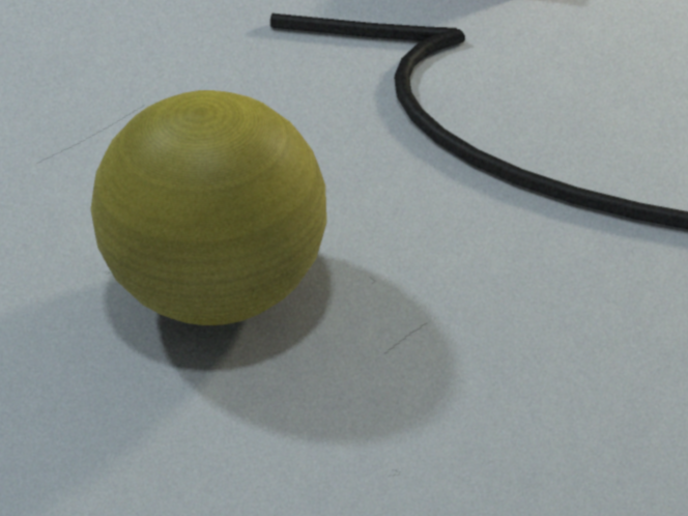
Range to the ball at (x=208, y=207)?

39.8cm

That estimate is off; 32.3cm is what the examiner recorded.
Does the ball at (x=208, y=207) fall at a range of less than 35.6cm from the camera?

Yes

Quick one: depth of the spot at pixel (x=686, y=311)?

36.4cm

